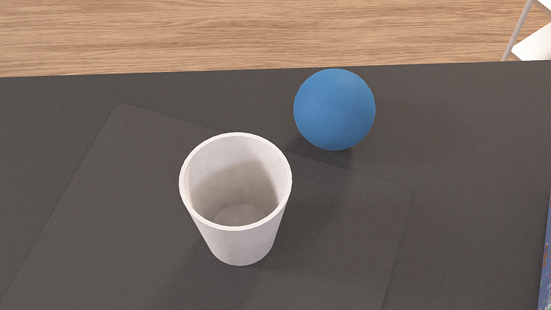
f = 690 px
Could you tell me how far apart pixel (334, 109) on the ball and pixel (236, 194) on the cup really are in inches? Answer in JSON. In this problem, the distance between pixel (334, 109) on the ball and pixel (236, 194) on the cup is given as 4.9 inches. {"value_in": 4.9}
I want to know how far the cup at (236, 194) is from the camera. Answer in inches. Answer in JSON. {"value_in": 26.1}
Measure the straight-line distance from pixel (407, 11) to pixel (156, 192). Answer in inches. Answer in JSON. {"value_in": 66.1}
